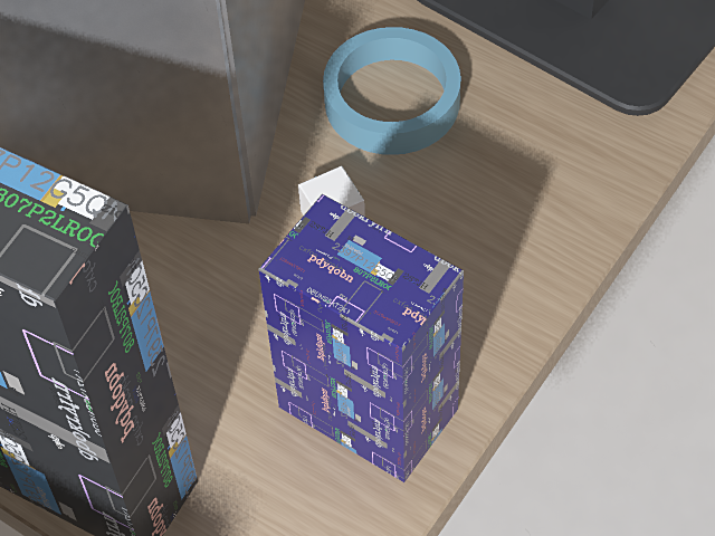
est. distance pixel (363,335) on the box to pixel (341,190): 22.1 cm
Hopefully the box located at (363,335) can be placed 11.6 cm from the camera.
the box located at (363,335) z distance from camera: 88.8 cm
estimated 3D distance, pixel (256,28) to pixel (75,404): 31.8 cm
